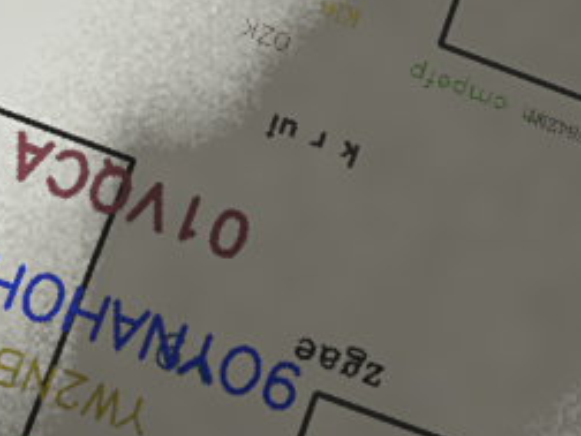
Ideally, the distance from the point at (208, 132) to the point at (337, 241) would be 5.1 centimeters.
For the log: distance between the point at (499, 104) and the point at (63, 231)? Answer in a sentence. Going straight from the point at (499, 104) to the point at (63, 231) covers 11.1 centimeters.
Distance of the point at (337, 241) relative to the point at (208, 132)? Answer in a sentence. From the point at (208, 132) to the point at (337, 241) it is 4.1 centimeters.
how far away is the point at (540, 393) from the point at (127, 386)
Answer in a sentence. The Euclidean distance from the point at (127, 386) to the point at (540, 393) measures 9.8 centimeters.
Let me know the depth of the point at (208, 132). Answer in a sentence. Seen from the camera, the point at (208, 132) lies at a depth of 17.4 centimeters.
